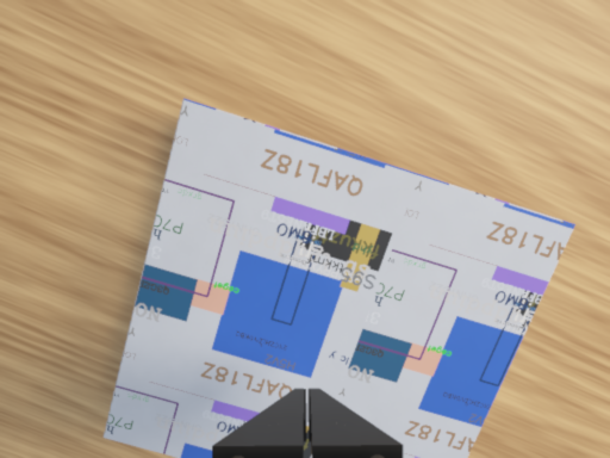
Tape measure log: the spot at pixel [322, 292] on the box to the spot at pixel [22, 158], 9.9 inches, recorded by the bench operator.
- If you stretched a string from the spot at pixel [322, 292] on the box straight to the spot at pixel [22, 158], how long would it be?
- 9.9 inches
